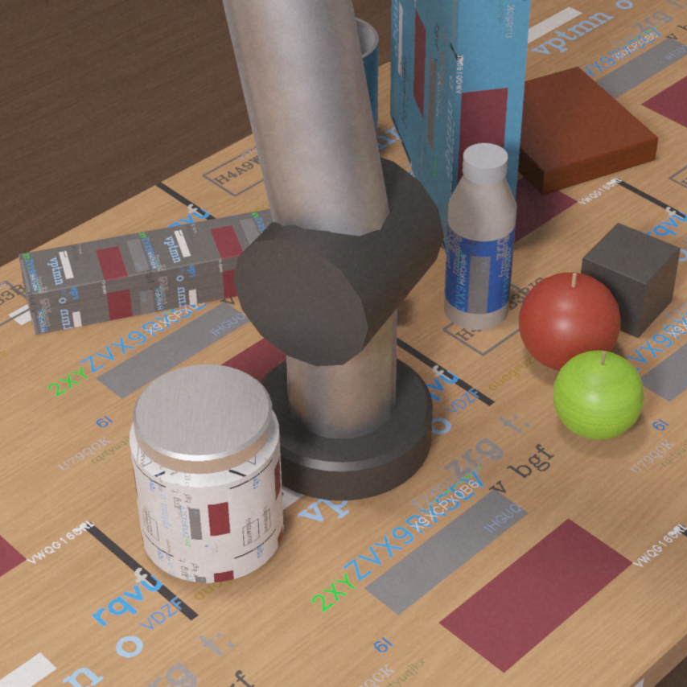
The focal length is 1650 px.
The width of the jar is 9 centimetres.
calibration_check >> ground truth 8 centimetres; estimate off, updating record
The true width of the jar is 8 centimetres.
